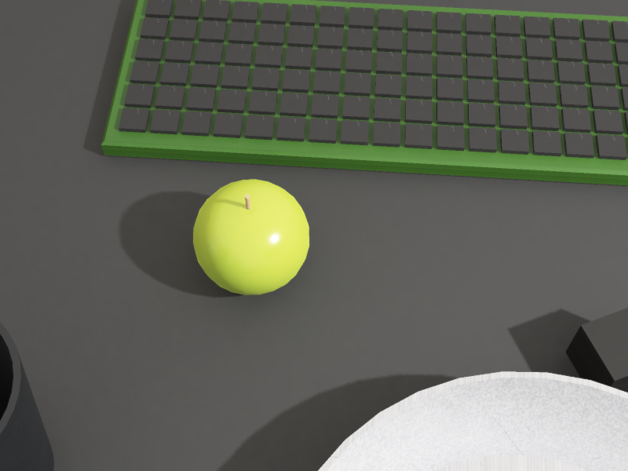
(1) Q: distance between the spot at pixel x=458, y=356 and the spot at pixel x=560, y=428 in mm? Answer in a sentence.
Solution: From the spot at pixel x=458, y=356 to the spot at pixel x=560, y=428 it is 67 mm.
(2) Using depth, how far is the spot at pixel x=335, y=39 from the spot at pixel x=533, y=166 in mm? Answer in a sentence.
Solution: As the crow flies, the spot at pixel x=335, y=39 to the spot at pixel x=533, y=166 is 151 mm.
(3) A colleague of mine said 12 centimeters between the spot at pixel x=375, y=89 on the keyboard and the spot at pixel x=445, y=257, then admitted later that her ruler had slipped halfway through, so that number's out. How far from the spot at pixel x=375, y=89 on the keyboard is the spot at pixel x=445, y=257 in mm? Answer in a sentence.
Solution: The direct distance between the spot at pixel x=375, y=89 on the keyboard and the spot at pixel x=445, y=257 works out to 117 mm.
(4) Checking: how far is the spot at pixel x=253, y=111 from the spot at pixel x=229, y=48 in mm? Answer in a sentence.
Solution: From the spot at pixel x=253, y=111 to the spot at pixel x=229, y=48 it is 54 mm.
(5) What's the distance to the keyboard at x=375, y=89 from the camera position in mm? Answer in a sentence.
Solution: Seen from the camera, the keyboard at x=375, y=89 lies at a depth of 556 mm.
